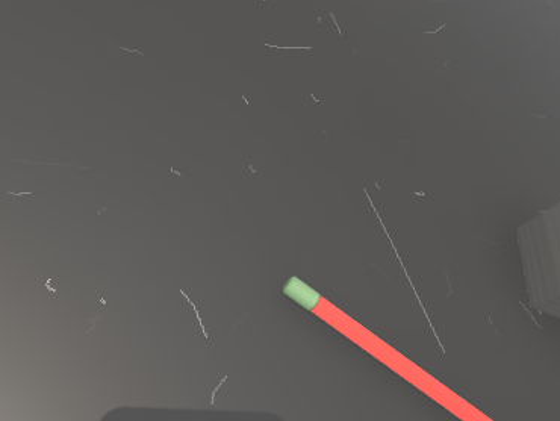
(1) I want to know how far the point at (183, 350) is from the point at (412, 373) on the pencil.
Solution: I get 0.101 metres.
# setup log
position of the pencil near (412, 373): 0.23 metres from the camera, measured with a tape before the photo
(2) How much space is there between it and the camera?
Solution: I'll go with the given 0.23 metres.
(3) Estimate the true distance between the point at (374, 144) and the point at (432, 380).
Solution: I get 0.137 metres.
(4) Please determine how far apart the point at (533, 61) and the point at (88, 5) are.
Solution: Straight line: 0.367 metres.
